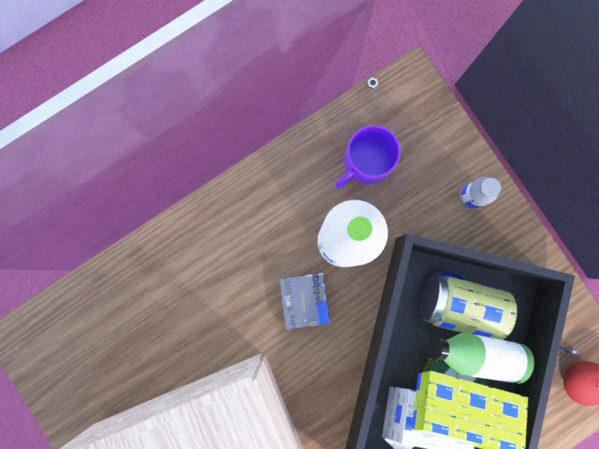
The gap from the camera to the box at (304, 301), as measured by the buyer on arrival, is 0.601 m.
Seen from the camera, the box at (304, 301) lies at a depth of 0.601 m.
